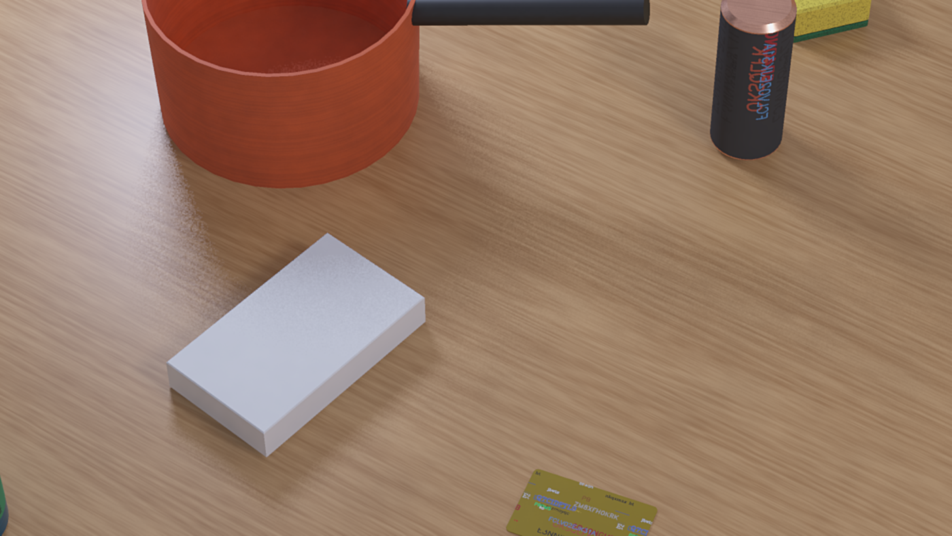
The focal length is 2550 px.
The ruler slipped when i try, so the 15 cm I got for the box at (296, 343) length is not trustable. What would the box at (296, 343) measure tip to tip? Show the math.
Depth: about 172.9 cm
Edges: (210, 415), (381, 269)
Size in pixels = sqrt((381 - 210)^2 + (415 - 269)^2) = 225 px
Actual size = depth * size in pixels / focal length = 172.9 * 225 / 2550 = 15.3 cm
